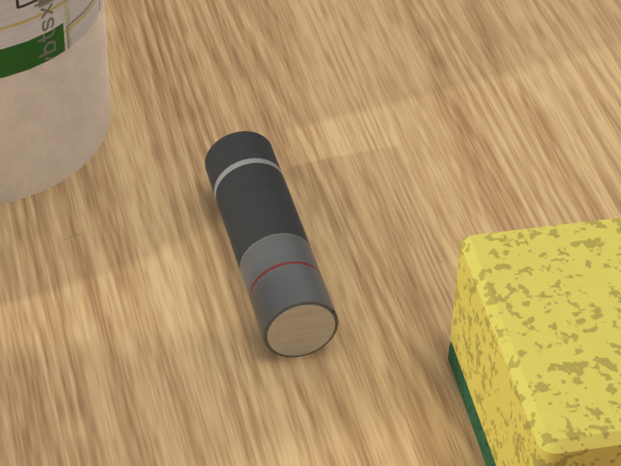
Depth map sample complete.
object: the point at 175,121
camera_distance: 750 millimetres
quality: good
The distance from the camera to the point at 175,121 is 750 millimetres.
